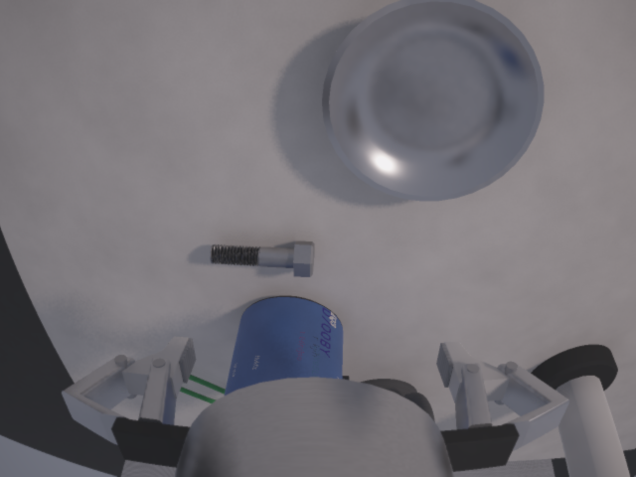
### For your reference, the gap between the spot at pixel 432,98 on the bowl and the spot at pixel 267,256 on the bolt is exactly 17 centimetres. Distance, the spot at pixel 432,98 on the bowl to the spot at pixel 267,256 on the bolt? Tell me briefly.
According to the information above, 17 centimetres.

